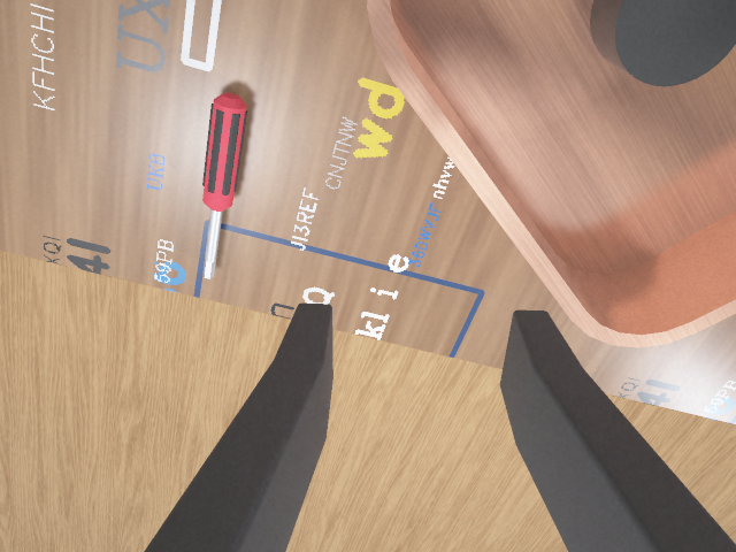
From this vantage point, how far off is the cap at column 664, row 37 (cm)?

18.9 centimeters.

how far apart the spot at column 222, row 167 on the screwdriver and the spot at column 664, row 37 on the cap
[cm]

17 centimeters.

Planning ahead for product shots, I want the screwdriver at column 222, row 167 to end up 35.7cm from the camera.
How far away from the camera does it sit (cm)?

23.4 centimeters.

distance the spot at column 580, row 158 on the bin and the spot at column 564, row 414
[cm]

17.9 centimeters.

